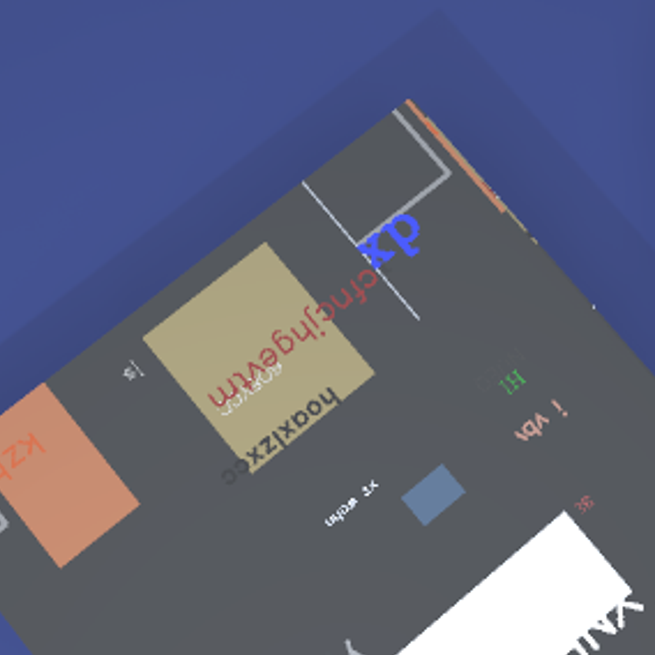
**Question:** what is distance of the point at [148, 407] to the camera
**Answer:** 9.2 inches

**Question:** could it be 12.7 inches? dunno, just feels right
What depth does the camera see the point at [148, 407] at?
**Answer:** 9.2 inches

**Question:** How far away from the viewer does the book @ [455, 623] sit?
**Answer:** 8.5 inches

